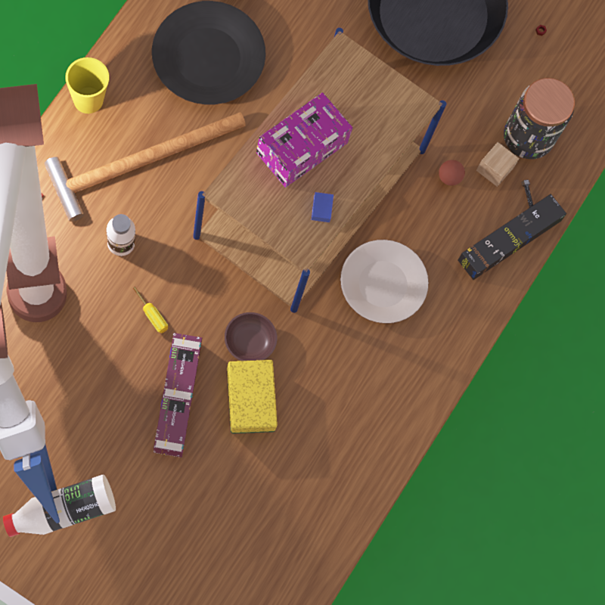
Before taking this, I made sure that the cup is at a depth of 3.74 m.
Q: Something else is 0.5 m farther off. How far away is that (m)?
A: 4.24 m.
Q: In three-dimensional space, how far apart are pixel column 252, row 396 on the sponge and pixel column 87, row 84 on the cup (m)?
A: About 0.8 m.
